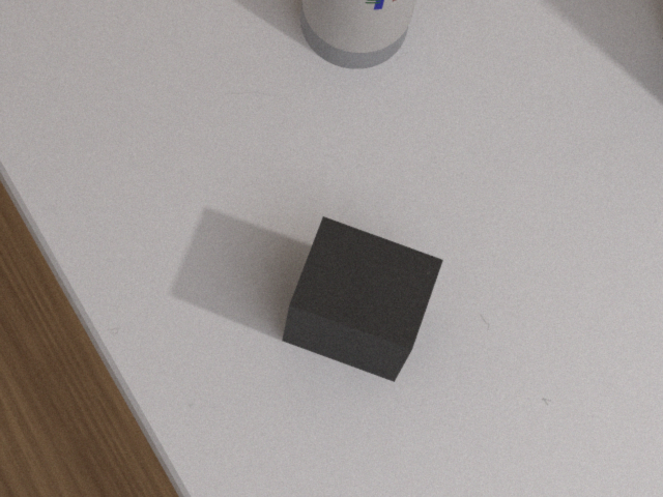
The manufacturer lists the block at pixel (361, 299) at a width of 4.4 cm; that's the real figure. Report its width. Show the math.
Actual size: about 4.4 cm (as stated)
So the width is 4.4 cm.
